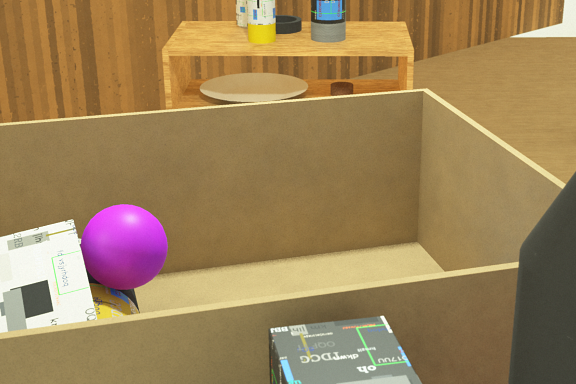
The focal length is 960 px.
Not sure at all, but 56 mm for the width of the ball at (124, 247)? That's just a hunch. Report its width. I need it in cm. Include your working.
Distance from the camera ≈ 73.5 cm
Endpoints: (82, 256), (165, 237)
Apparent size = √((165 - 82)² + (256 - 237)²) = 85 px
True size = distance from the camera · apparent size / focal length = 73.5 · 85 / 960 = 6.5 cm
